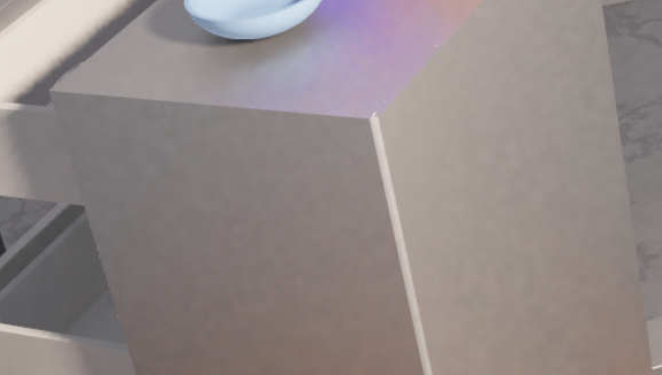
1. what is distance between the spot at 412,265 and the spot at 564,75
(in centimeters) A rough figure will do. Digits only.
25
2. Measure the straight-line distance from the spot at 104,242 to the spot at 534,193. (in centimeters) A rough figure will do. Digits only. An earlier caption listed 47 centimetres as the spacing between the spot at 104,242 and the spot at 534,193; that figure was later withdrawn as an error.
30
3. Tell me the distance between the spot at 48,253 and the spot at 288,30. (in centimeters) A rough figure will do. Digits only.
36
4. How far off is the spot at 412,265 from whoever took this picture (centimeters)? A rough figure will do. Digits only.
117
